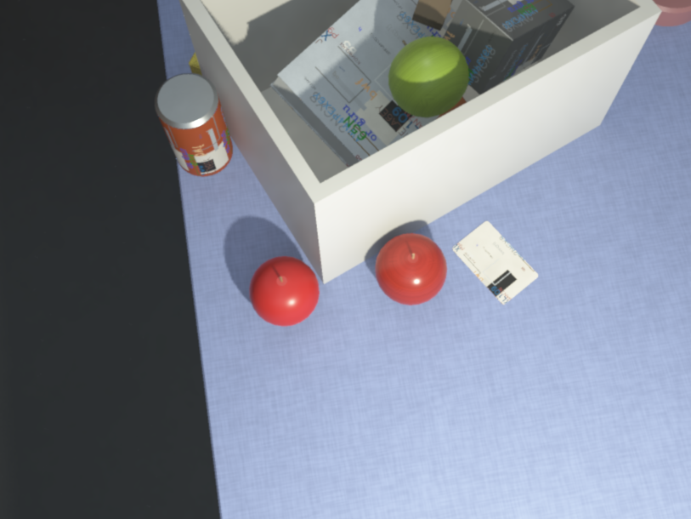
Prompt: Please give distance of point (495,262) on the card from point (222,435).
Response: 349 mm or so.

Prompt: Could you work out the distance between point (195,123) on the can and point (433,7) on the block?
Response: Estimated: 269 mm.

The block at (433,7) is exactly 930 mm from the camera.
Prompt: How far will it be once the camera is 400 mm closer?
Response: Going by the figure you gave, it's 530 mm.

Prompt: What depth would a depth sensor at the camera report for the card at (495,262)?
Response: The camera is 1028 mm from the card at (495,262).

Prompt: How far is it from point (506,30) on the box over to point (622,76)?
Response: 174 mm

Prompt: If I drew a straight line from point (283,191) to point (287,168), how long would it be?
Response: It comes to 99 mm.

